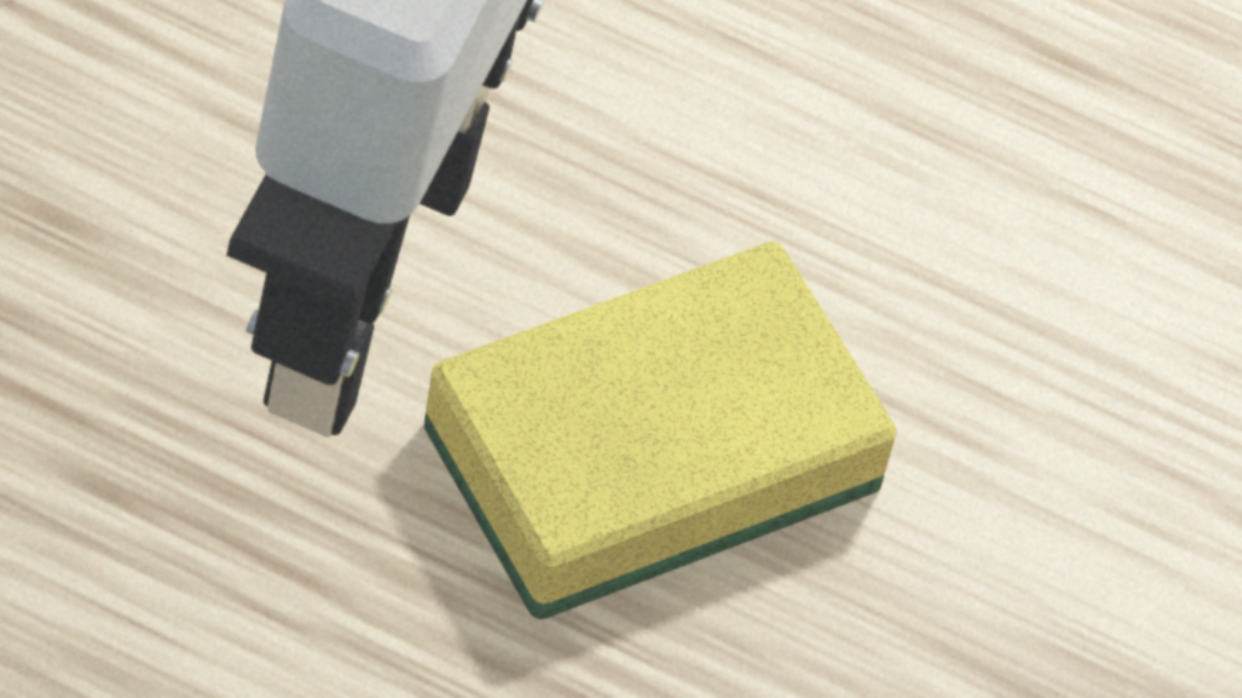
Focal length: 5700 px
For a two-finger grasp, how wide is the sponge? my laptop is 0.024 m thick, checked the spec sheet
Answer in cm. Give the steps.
Distance ≈ 130.5 cm
Opposite edges: (611, 299), (709, 556)
Size in the image = √((709 − 611)² + (556 − 299)²) = 275 px
True size = distance × size in the image / focal length = 130.5 × 275 / 5700 = 6.3 cm
